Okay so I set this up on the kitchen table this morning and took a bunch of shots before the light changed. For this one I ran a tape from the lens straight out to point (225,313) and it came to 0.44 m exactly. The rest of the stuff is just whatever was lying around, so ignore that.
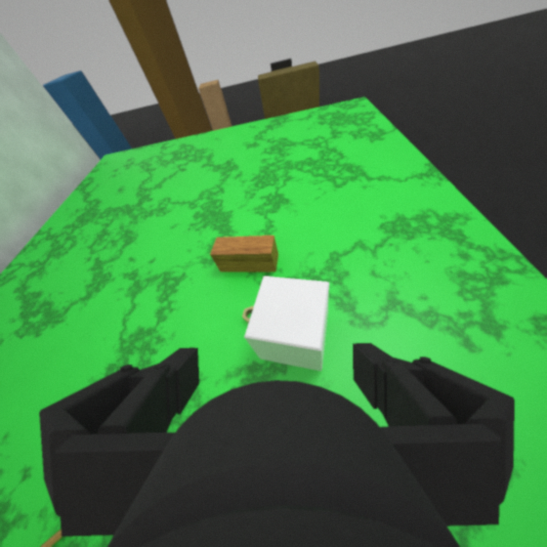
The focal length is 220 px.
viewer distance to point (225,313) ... 0.44 m
